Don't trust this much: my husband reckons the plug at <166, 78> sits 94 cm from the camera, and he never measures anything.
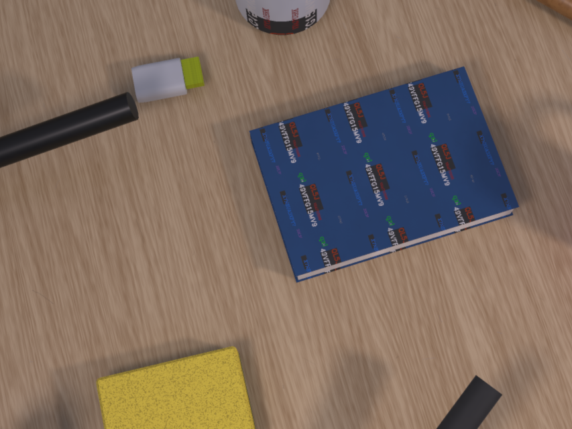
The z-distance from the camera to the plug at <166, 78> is 79.4 cm.
